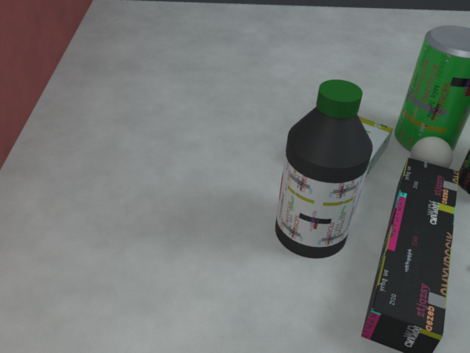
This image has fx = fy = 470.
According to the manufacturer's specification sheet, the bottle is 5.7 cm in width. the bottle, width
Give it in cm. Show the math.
Real span = 5.7 cm (your figure)
There's nothing to calculate: the width is 5.7 cm.
